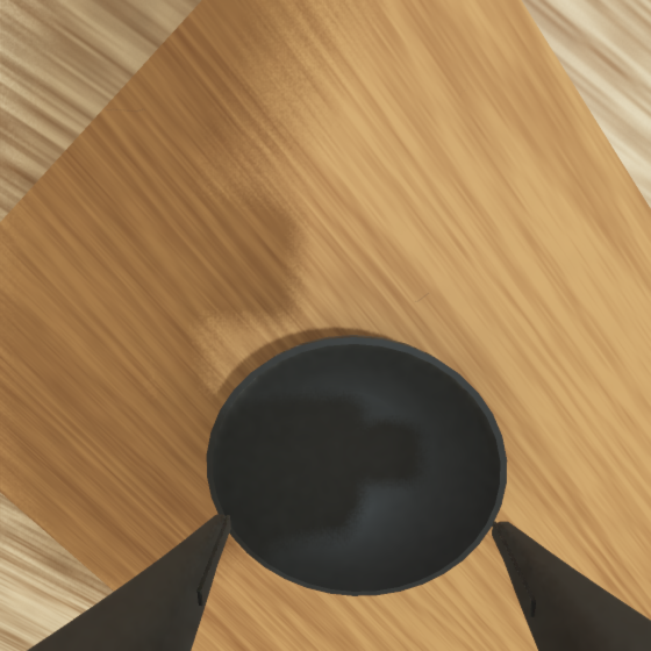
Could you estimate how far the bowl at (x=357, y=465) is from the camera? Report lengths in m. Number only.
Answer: 0.233
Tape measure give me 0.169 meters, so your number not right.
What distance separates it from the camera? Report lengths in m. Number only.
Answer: 0.169
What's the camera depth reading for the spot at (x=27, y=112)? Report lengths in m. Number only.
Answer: 0.142
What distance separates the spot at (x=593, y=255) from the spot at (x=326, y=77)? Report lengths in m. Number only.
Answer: 0.109
